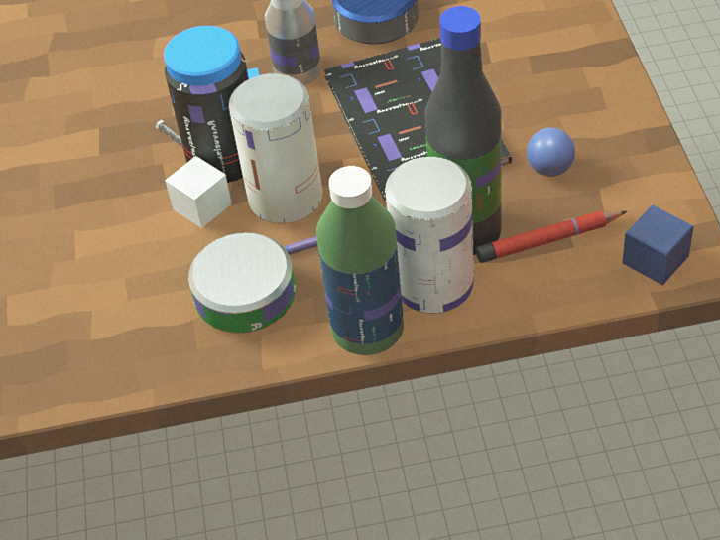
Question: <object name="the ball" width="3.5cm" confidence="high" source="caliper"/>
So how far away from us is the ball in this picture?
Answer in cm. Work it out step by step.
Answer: Actual size ≈ 3.5 cm, as given
Edge pixels: (527, 152), (574, 152)
Size in pixels = 574 - 527 = 47 px
Focal length ≈ 1350 px
Depth = focal length × actual size / size in pixels = 1350 × 3.5 / 47 = 100.5 cm
